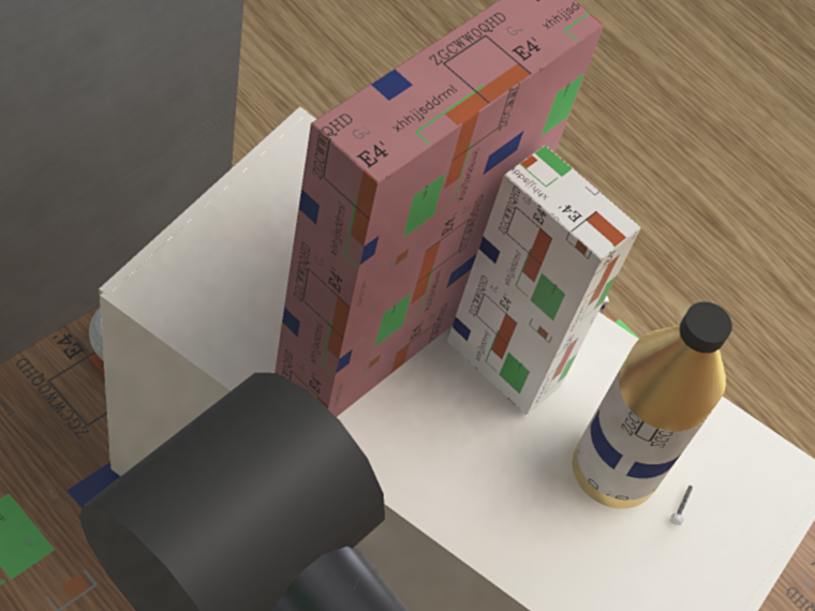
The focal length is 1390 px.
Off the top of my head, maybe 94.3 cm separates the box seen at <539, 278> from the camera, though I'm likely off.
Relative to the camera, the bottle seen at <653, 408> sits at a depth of 90.3 cm.
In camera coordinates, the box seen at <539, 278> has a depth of 93.1 cm.
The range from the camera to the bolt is 101.8 cm.
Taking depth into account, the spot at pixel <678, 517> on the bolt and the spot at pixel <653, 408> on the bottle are 14.5 cm apart.
